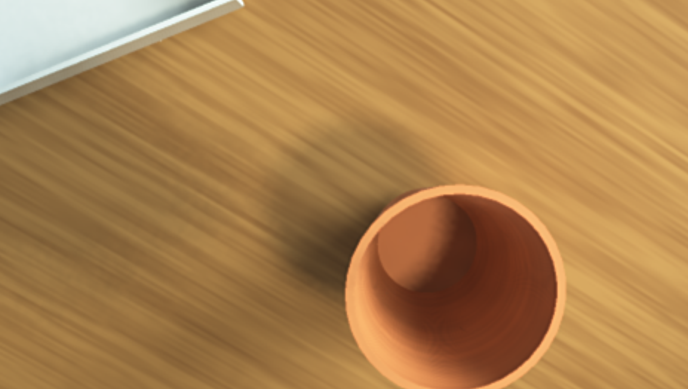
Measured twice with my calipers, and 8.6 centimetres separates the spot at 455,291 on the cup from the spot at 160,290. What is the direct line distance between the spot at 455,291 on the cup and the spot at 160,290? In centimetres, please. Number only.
8.6

